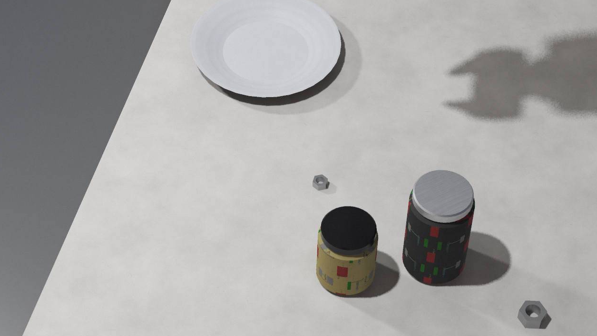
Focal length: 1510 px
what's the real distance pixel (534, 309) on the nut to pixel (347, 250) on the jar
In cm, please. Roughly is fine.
27
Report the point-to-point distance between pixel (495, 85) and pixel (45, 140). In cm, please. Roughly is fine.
106
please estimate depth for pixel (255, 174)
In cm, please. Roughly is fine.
213
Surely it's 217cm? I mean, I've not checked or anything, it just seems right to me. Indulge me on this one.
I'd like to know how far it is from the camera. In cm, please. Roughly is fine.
213
